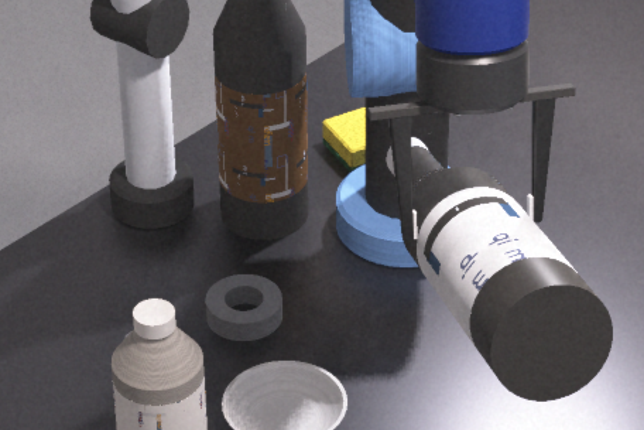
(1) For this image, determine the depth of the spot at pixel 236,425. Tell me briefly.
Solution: 167 cm.
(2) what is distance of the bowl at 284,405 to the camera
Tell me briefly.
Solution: Depth: 170 cm.
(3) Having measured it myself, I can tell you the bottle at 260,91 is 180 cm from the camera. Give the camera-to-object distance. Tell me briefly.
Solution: 180 cm, going by the figure you gave.
